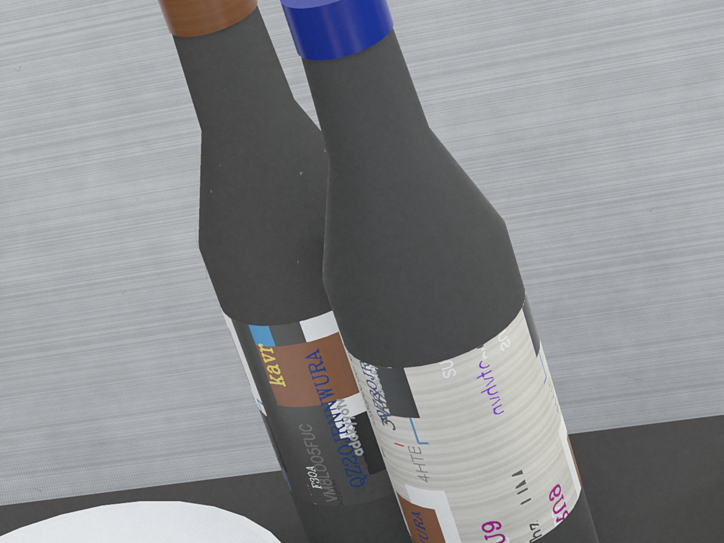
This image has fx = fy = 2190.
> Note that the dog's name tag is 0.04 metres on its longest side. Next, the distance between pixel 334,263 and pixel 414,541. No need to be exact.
0.11 metres
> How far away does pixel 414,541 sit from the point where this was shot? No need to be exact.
0.73 metres.
